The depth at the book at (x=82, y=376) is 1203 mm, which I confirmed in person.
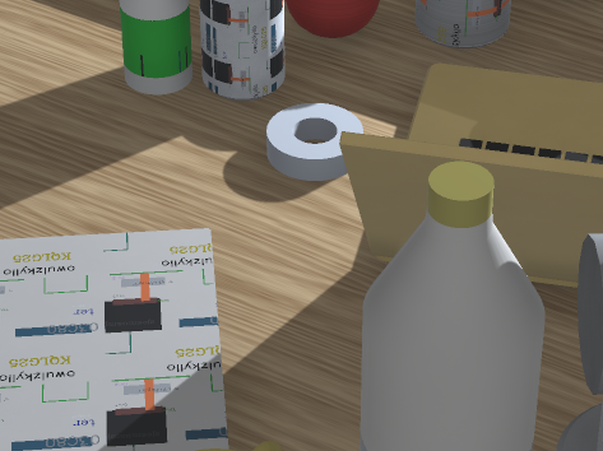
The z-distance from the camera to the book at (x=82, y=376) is 1203 mm.
